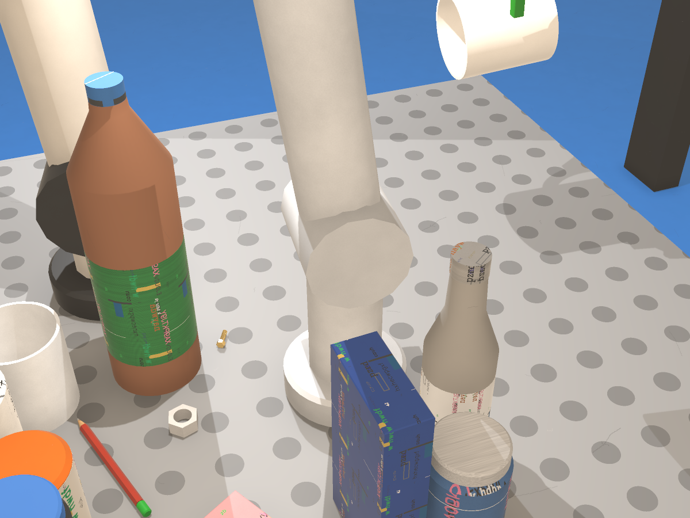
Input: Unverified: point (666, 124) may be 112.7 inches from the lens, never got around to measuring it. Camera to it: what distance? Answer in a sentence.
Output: The depth is 96.6 inches.
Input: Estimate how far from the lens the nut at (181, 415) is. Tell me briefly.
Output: 31.5 inches.
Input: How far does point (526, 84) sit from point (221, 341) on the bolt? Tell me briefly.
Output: Estimated: 98.9 inches.
